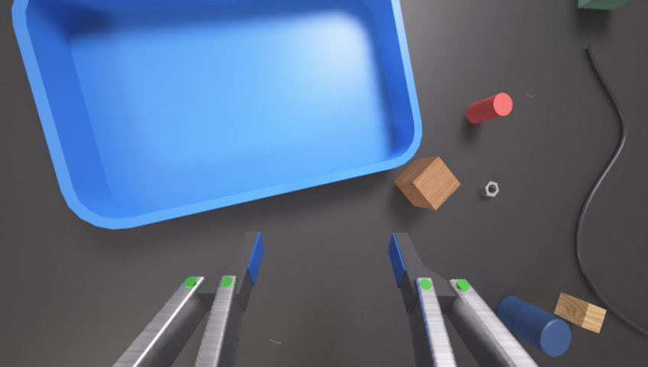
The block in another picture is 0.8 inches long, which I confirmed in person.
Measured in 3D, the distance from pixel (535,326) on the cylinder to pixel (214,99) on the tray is 12.2 inches.
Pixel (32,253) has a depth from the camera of 6 inches.
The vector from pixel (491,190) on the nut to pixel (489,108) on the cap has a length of 3 inches.
